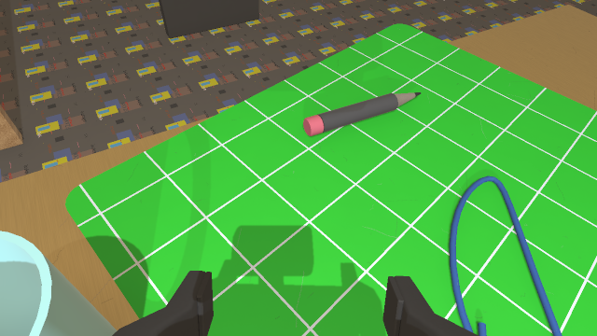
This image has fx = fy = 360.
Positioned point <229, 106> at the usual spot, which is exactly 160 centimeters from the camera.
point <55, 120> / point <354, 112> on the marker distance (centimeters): 157
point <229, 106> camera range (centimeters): 160
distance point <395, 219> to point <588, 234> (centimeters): 14
